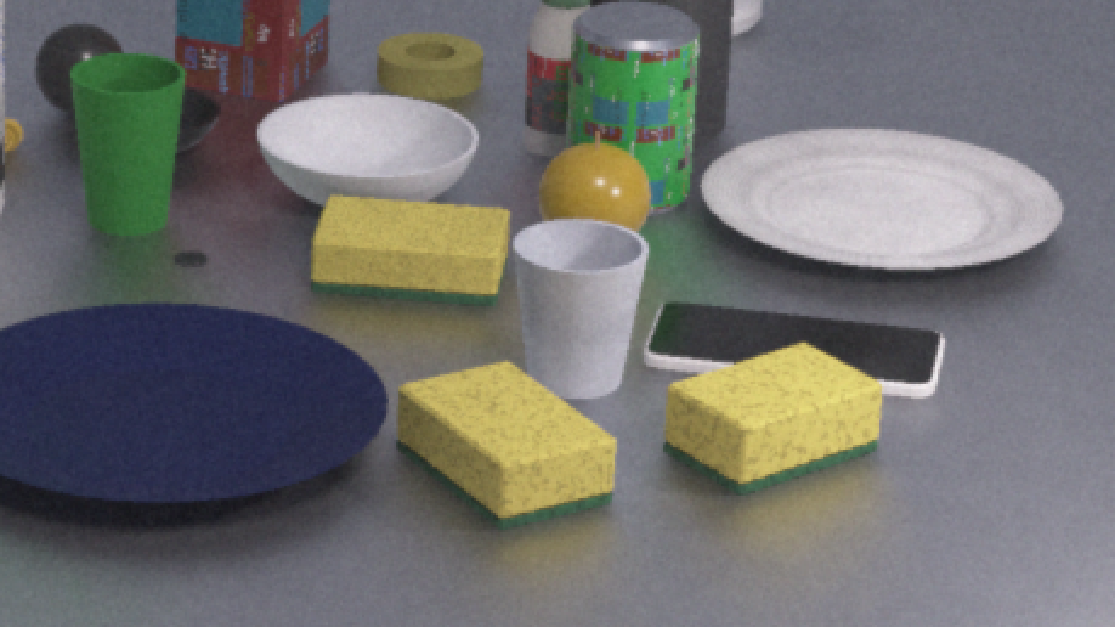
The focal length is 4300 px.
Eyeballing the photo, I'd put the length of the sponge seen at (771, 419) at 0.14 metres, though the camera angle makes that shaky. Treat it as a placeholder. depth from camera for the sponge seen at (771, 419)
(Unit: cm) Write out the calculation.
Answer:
True size ≈ 11.6 cm
Edge pixels: (667, 452), (880, 385)
Size in pixels = √((880 - 667)² + (452 - 385)²) = 223 px
Distance = focal length × true size / size in pixels = 4300 × 11.6 / 223 = 223.7 cm
